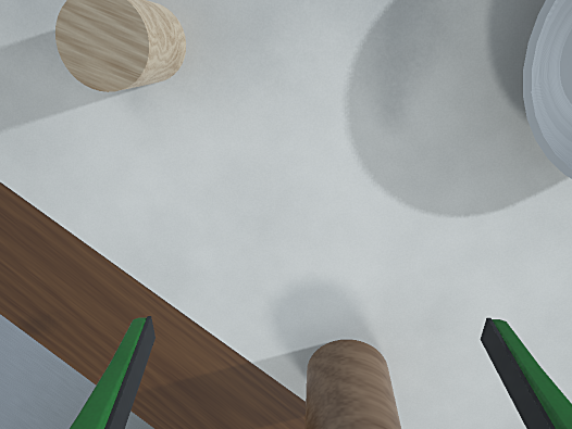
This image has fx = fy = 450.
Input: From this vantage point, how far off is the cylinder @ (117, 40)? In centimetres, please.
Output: 15.8
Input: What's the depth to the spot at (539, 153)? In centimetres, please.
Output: 21
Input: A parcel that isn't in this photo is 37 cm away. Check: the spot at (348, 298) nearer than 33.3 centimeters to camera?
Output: yes
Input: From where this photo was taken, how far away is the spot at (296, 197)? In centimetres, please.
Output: 22.4
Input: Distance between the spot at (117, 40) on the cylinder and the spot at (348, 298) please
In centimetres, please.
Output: 16.5
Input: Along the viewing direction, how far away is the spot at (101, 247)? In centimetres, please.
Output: 24.2
